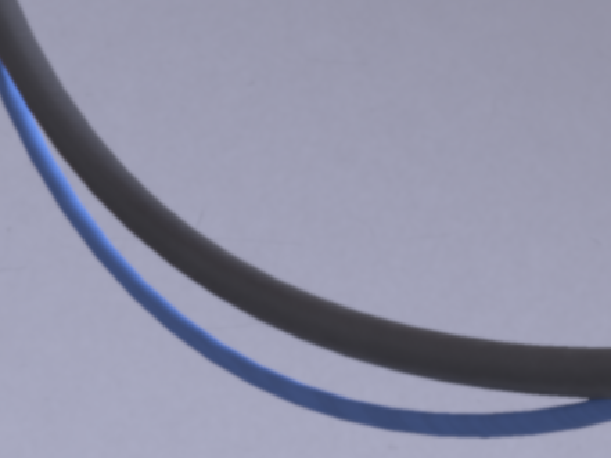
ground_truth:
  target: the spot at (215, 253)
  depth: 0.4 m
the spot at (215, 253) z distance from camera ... 0.4 m
